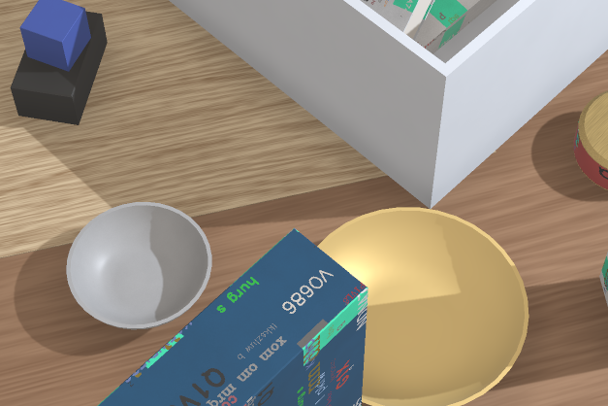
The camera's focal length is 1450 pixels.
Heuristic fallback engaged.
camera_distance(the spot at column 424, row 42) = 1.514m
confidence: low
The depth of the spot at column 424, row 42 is 1.178m.
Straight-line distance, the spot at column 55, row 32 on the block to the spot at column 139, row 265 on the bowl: 0.196m.
